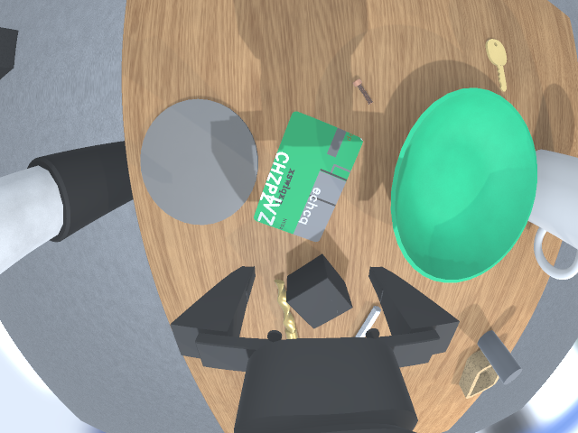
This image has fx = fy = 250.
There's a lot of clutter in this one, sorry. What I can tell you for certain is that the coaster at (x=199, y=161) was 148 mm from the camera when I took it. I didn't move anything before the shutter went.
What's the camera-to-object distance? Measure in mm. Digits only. 148
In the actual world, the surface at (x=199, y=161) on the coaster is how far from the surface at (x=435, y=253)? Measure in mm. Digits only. 169
